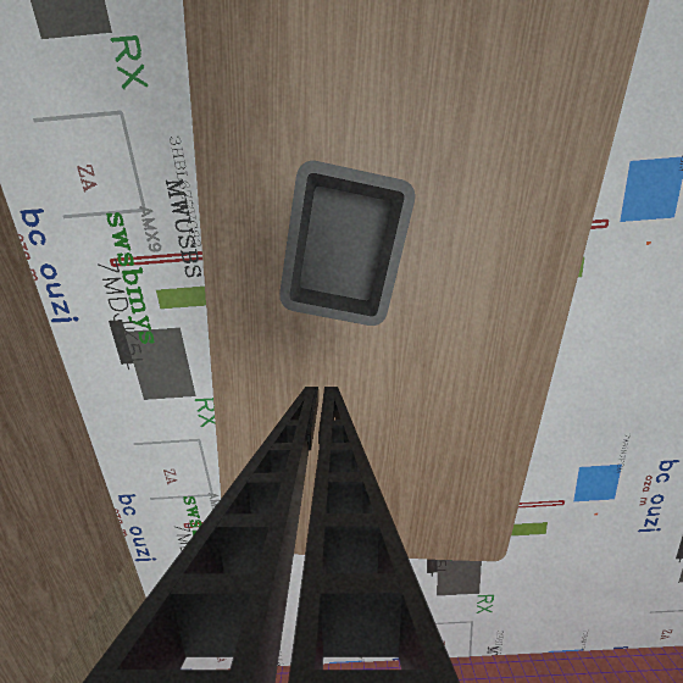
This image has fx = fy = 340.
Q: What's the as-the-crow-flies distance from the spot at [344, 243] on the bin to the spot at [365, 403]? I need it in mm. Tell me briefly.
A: Around 170mm, point to point.
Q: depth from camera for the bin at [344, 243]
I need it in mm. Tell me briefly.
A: That's 314mm.
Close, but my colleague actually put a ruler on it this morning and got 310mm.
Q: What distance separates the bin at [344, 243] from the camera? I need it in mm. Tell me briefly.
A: It's 310mm.
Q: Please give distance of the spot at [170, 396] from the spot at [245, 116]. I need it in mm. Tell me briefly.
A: It comes to 283mm.
